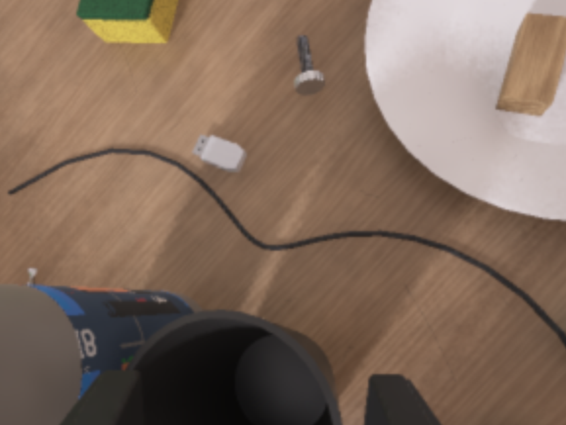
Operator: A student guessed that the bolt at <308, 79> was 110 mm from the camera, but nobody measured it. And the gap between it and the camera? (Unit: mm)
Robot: Approx. 250 mm.
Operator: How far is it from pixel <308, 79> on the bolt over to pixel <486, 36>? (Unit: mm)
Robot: Approx. 107 mm.
